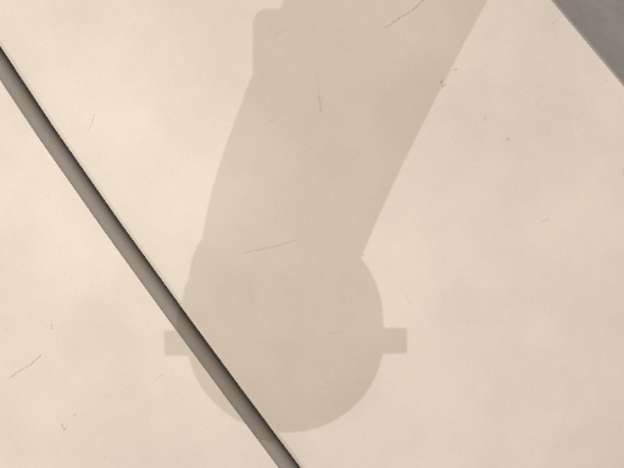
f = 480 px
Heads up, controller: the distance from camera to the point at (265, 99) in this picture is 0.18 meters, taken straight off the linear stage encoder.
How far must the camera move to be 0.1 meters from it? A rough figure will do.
0.08 meters
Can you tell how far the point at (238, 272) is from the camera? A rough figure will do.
0.19 meters
